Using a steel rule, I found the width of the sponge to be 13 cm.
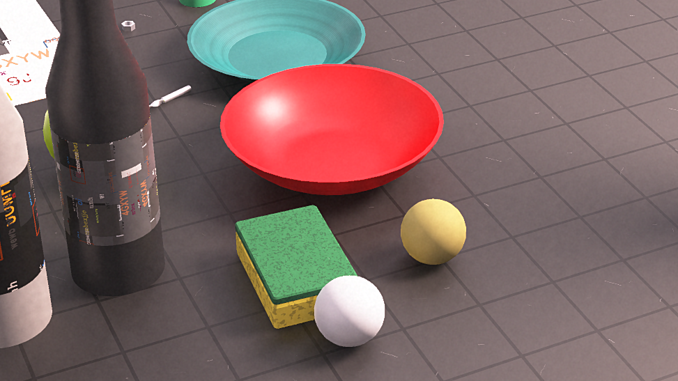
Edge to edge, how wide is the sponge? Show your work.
Physical size ≈ 13.0 cm (from the question)
No estimate is needed, so the answer is 13.0 cm.
